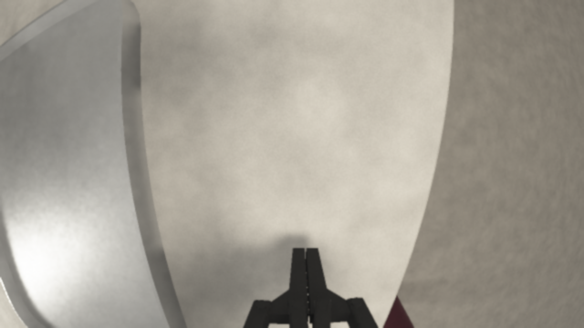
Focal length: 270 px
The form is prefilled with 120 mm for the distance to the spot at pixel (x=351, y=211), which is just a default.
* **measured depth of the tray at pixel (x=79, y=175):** 154 mm
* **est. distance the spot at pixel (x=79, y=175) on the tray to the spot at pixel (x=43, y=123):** 62 mm
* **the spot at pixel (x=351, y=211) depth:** 151 mm
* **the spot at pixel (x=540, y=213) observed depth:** 755 mm
